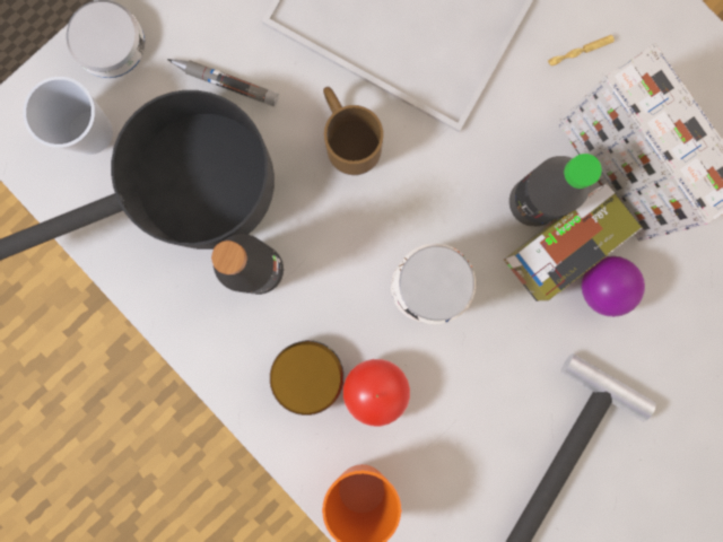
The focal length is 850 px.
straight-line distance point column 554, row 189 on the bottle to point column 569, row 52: 257 millimeters
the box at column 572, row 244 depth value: 935 millimeters
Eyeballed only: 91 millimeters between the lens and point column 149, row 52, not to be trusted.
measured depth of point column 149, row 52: 1018 millimeters
